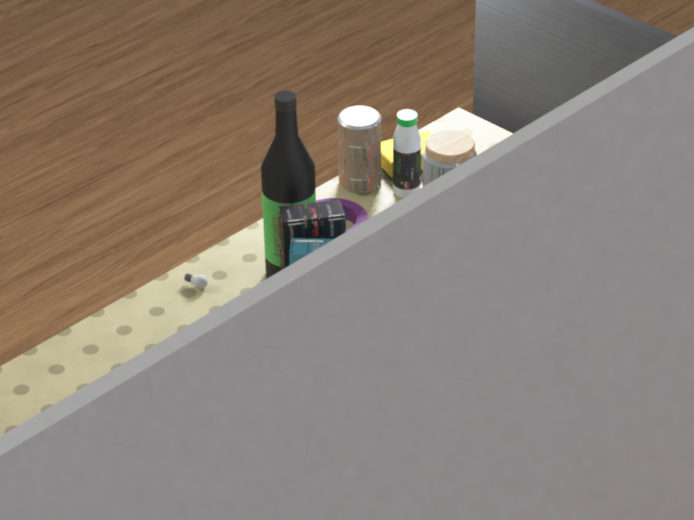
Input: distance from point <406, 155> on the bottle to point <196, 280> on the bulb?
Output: From point <406, 155> on the bottle to point <196, 280> on the bulb it is 1.3 feet.
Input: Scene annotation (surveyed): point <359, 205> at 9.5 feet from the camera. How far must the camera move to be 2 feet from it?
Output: It works out to 7.5 feet.
